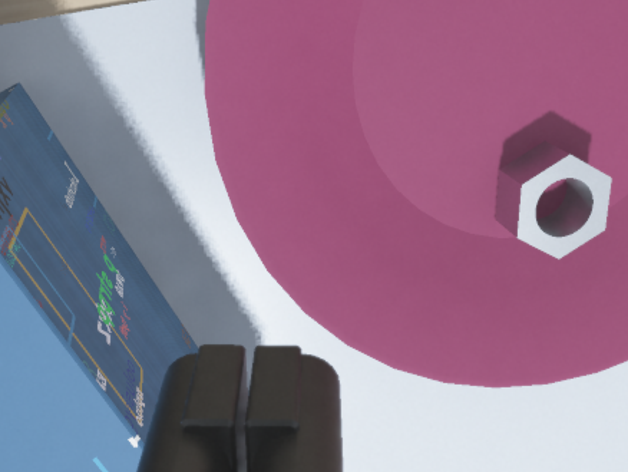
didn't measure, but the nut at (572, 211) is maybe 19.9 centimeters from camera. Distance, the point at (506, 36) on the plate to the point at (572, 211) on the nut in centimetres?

It comes to 6.6 centimeters.

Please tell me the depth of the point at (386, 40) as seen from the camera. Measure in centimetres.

Estimated at 23.4 centimeters.

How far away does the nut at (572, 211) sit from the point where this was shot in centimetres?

Depth: 26.3 centimeters.

